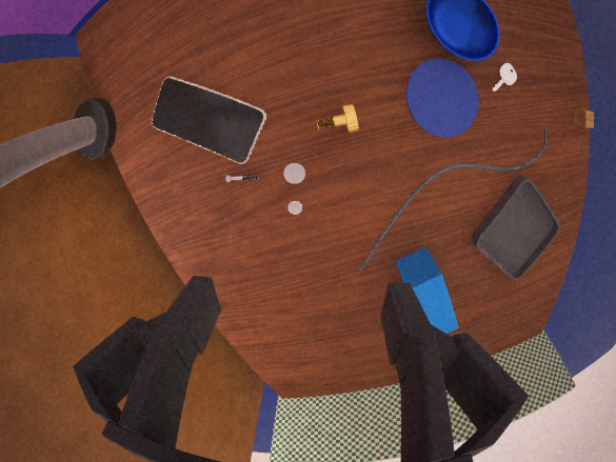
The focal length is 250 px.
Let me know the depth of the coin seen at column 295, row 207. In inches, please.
approximately 12.2 inches
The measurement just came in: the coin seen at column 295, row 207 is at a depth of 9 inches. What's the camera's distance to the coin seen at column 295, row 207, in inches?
9 inches
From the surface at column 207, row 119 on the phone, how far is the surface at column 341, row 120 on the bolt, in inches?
approximately 4.3 inches
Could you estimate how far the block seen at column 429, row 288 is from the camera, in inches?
approximately 8.2 inches
